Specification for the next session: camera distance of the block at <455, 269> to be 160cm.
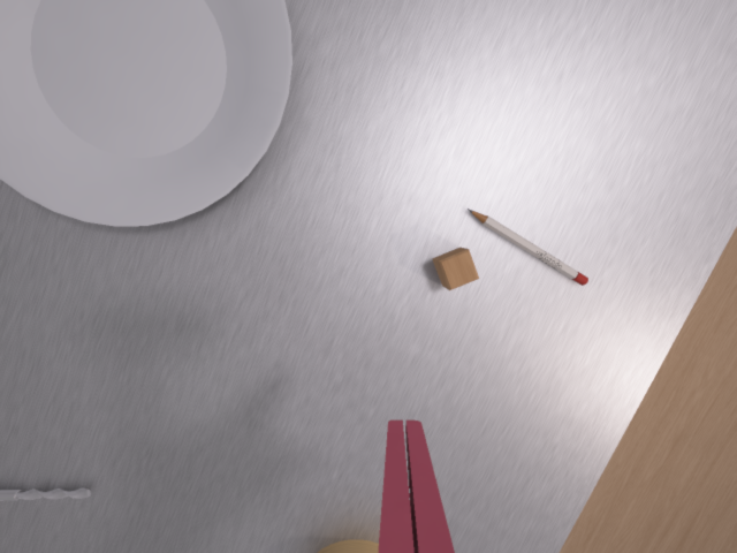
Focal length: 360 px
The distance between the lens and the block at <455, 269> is 25cm.
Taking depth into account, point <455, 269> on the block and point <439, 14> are 17cm apart.
